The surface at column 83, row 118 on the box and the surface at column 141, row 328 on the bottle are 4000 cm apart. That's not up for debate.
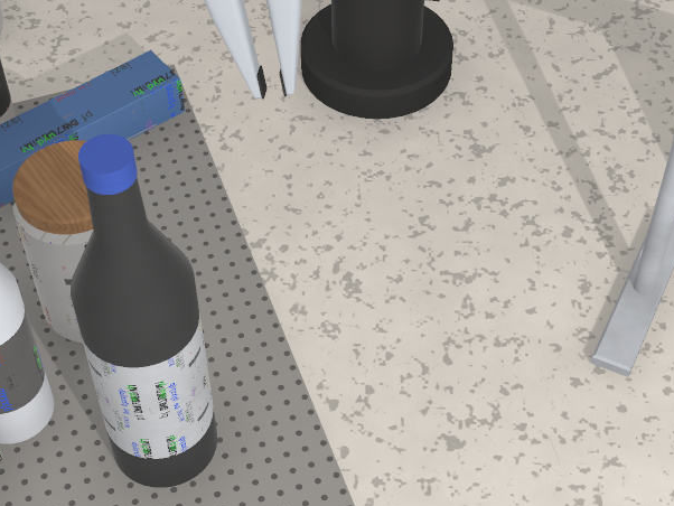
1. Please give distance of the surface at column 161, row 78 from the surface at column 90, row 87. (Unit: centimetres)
6.2 cm
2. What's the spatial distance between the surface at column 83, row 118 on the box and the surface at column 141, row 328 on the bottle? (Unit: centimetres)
4000 cm can't be right. It looks like about 37.2 cm.
